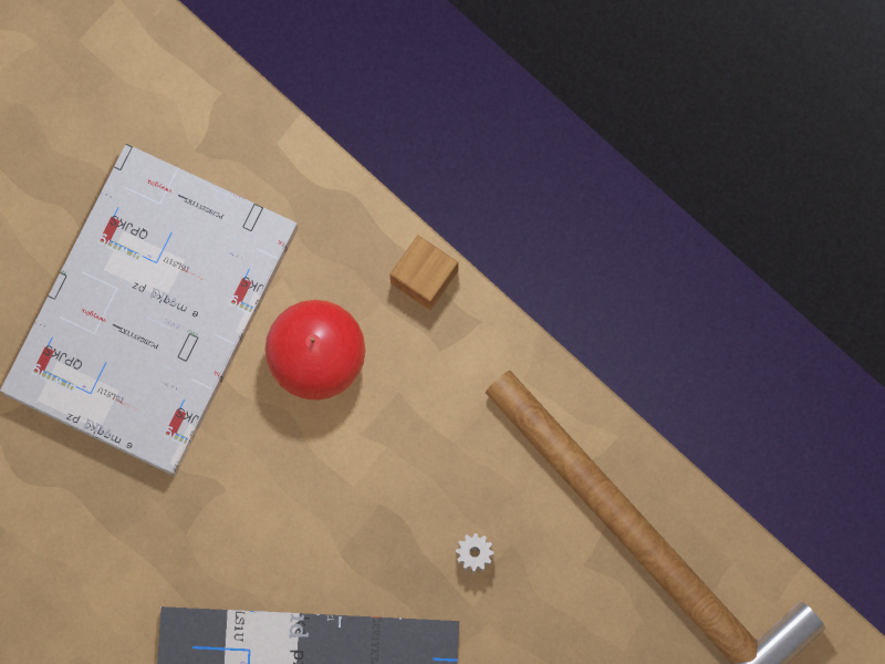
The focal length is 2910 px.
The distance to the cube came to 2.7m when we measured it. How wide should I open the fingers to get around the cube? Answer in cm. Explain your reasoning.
Depth = 270.0 cm, as given
Endpoints: (402, 257), (446, 287)
Span in pixels = sqrt((446 - 402)^2 + (287 - 257)^2) = 53 px
Actual span = depth * span in pixels / focal length = 270.0 * 53 / 2910 = 4.9 cm
